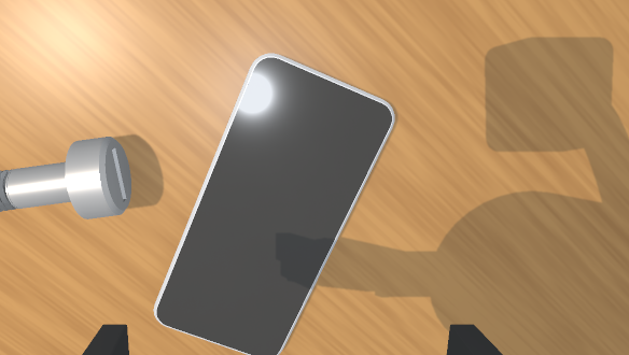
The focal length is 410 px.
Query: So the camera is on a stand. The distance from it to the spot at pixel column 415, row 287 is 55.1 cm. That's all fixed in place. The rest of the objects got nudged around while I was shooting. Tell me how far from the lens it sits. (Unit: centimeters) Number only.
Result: 55.1
